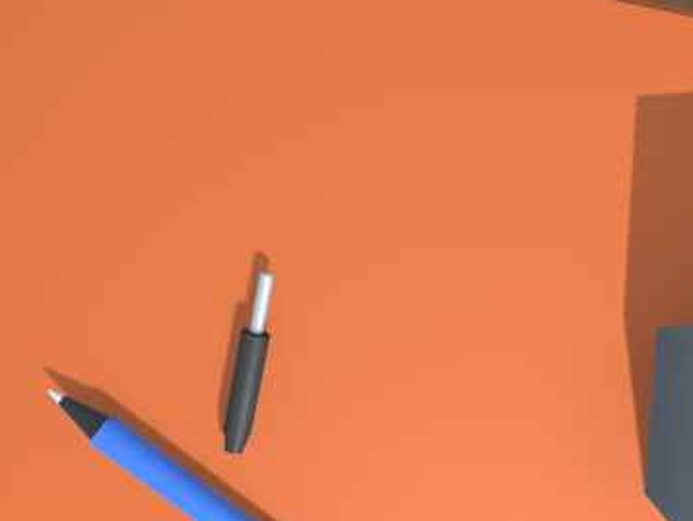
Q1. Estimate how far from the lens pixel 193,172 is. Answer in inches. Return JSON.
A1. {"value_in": 8.1}

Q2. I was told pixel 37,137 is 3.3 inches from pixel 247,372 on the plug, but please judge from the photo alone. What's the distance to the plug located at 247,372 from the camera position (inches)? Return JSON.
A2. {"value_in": 8.2}

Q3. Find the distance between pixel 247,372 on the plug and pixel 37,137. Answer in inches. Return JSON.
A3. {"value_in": 3.4}

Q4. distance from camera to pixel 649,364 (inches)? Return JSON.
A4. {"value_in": 8.6}

